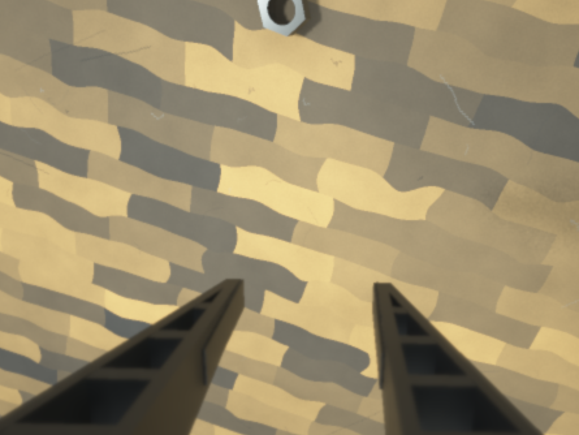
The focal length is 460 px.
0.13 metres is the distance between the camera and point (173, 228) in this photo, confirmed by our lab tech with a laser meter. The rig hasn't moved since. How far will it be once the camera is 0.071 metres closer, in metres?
That comes to 0.059 metres.
